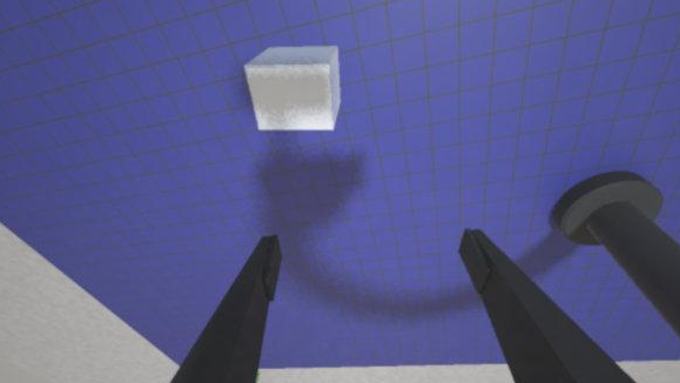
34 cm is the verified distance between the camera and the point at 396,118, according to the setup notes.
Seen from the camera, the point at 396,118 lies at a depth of 34 cm.
